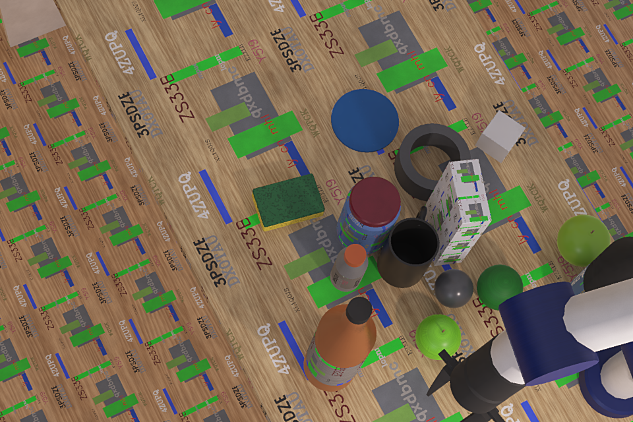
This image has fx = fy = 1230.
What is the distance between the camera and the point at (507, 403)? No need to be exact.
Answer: 1.8 metres
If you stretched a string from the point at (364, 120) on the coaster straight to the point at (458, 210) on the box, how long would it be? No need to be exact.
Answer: 0.3 metres
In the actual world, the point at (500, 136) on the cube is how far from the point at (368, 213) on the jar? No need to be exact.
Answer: 0.3 metres
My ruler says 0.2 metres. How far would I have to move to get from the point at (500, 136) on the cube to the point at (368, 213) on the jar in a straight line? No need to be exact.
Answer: 0.2 metres
